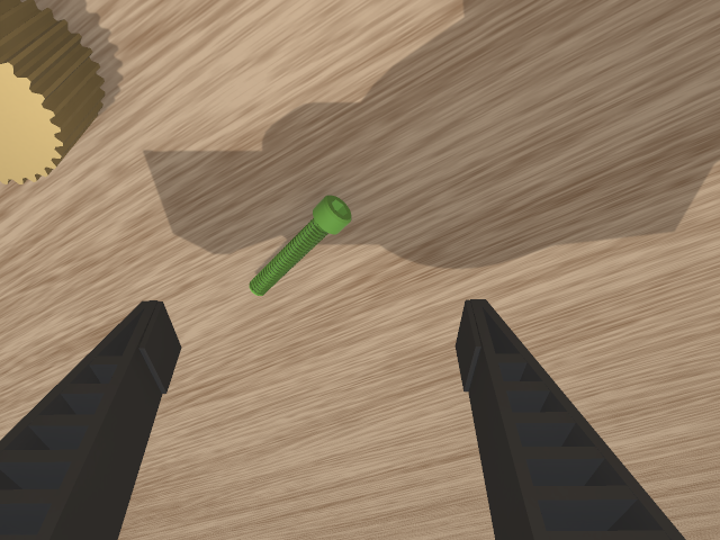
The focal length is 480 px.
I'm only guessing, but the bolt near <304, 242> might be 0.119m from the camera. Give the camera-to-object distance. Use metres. 0.131m
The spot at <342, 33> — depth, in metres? 0.1m
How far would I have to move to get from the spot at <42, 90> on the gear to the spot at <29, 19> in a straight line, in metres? 0.016m
